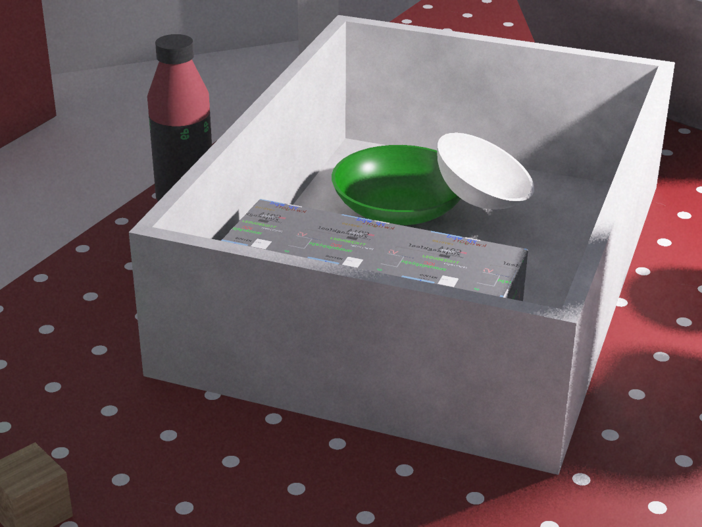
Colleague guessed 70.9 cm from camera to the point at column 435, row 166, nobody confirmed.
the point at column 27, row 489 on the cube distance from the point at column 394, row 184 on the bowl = 48.3 cm
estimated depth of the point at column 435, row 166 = 115.5 cm
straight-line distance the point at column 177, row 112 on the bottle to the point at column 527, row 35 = 53.4 cm
